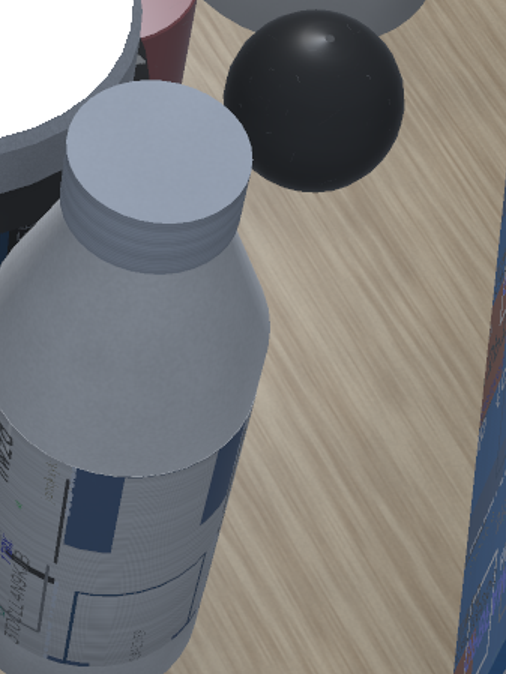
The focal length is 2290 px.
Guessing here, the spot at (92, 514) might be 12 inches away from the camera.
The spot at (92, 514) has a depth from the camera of 16.1 inches.
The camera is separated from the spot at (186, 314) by 14.9 inches.
